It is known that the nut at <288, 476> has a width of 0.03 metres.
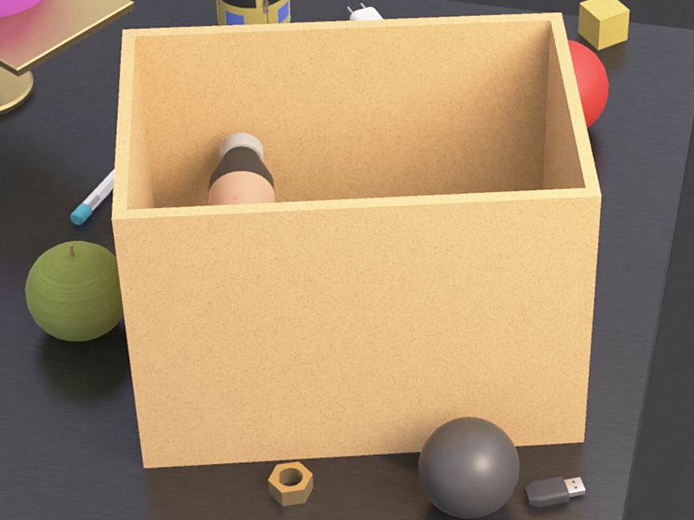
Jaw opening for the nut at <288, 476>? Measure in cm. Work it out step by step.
True size = 3.0 cm (from the question)
There's nothing to calculate: the width is 3.0 cm.
